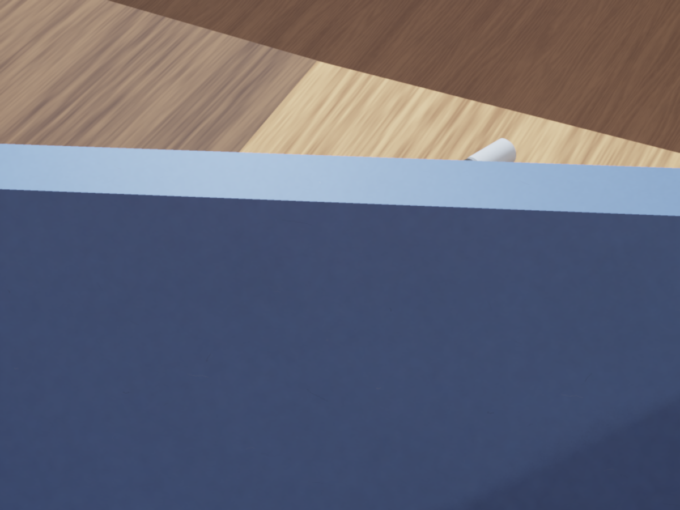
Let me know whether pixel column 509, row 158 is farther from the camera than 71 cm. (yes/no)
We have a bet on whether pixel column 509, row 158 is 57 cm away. no
